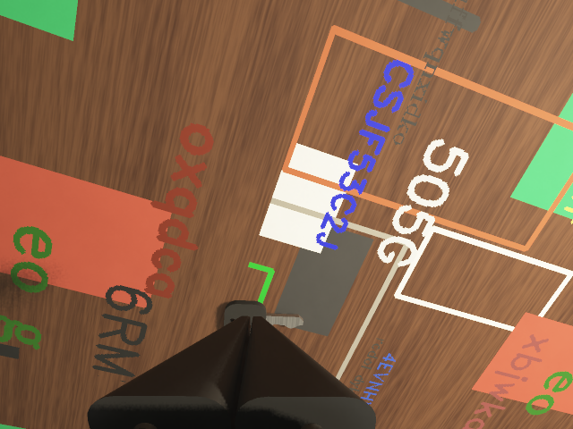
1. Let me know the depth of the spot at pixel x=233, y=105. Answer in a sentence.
Its depth is about 6.5 inches.
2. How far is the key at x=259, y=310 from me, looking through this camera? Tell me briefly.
Estimated at 8 inches.
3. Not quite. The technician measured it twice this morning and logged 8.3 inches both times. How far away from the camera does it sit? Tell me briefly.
From what you told me, 8.3 inches.
